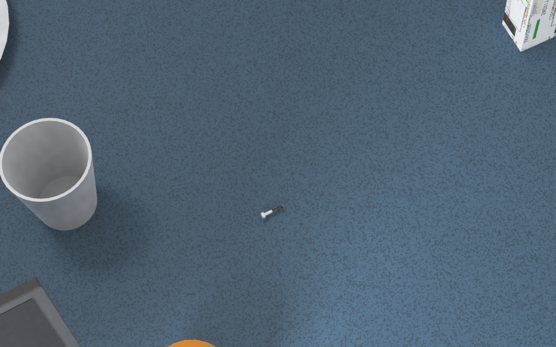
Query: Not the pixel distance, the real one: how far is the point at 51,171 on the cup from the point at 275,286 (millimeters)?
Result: Somewhere around 258 mm.
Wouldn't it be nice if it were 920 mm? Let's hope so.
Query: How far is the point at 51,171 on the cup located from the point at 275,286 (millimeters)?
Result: Roughly 258 mm in a straight line.
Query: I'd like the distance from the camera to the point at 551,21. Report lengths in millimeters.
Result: Its depth is about 1274 mm.
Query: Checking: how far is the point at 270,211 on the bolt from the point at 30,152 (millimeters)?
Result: Close to 245 mm.
